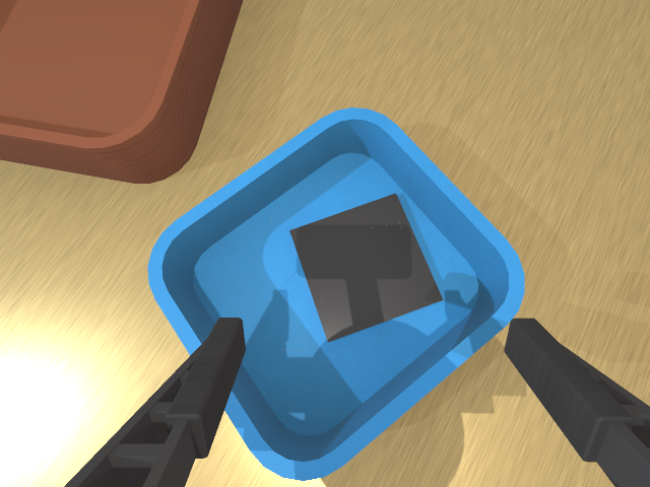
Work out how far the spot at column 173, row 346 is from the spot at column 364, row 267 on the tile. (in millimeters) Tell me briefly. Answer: Somewhere around 105 mm.
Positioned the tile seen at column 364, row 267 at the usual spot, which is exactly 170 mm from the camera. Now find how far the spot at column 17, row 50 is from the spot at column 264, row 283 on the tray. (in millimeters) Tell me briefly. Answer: 224 mm
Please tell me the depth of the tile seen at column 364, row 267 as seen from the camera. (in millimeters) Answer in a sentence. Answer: I'll go with the given 170 mm.
